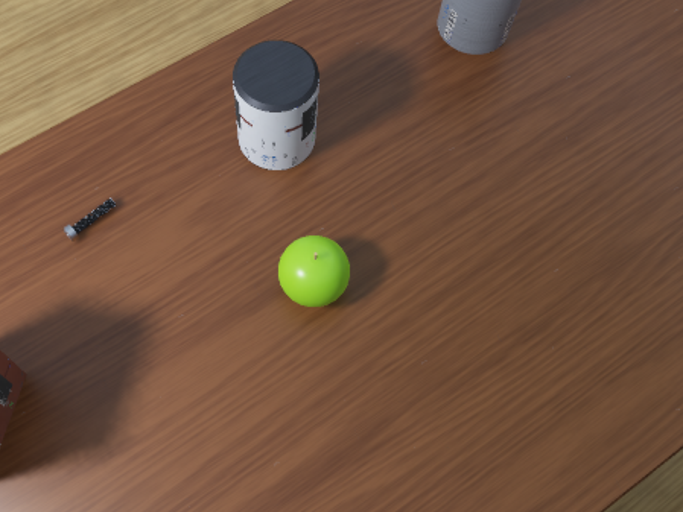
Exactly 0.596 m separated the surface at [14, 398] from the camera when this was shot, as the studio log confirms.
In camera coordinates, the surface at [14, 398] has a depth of 0.596 m.
